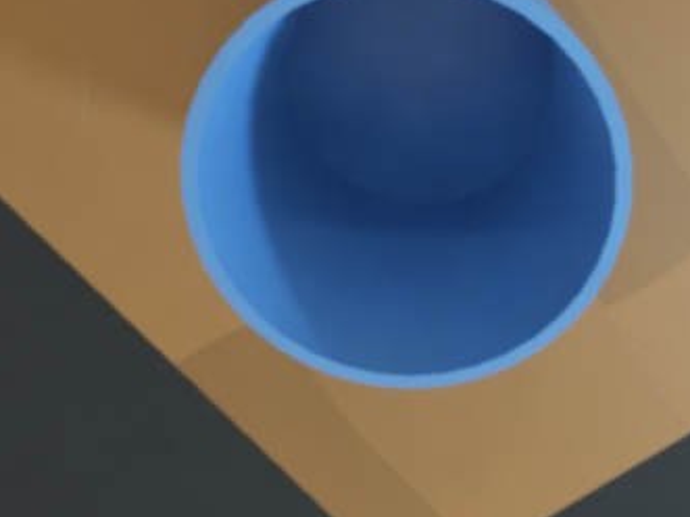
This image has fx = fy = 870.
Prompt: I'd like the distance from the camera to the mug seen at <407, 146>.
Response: It's roughly 26.9 centimetres from the lens.

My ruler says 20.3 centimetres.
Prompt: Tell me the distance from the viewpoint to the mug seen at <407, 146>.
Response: The depth is 20.3 centimetres.

